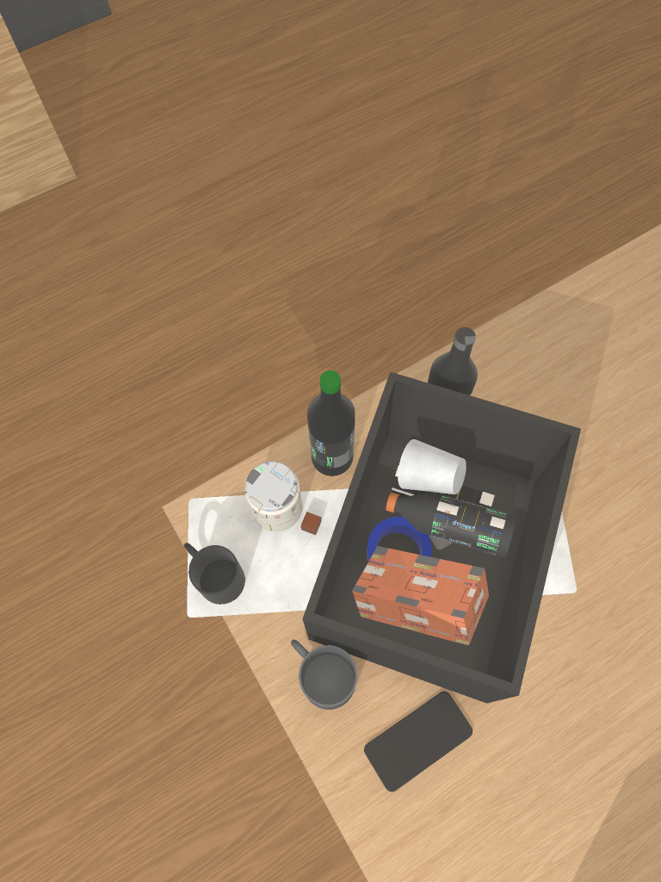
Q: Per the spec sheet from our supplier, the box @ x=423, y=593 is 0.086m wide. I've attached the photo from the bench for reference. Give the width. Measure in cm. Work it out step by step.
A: Actual span = 8.6 cm (given)
So the width is 8.6 cm.
